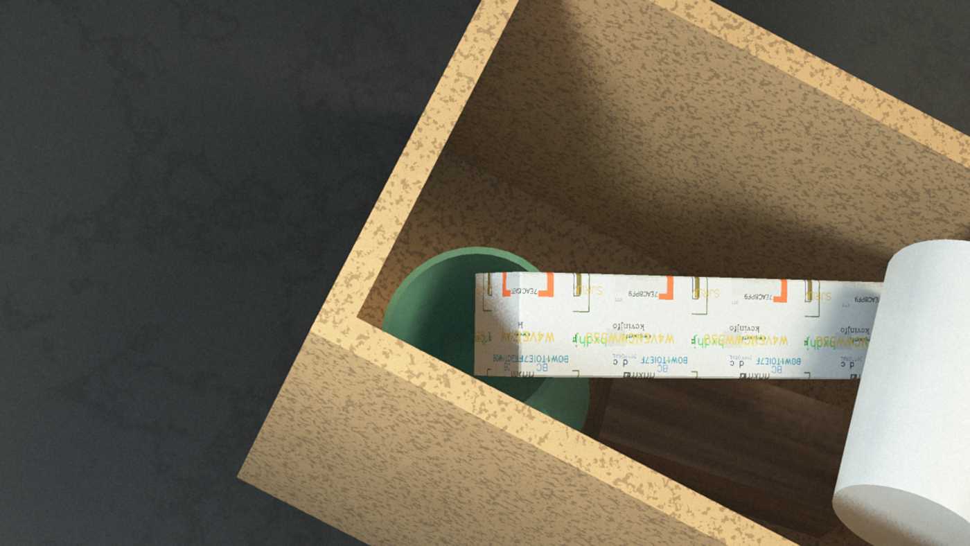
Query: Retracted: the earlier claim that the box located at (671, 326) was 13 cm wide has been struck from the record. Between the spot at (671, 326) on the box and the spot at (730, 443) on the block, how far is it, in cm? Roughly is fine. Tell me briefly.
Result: That's roughly 14 cm.
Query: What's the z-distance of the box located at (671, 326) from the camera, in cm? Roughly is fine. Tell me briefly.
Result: 100 cm or so.
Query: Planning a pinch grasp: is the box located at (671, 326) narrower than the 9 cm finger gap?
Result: yes
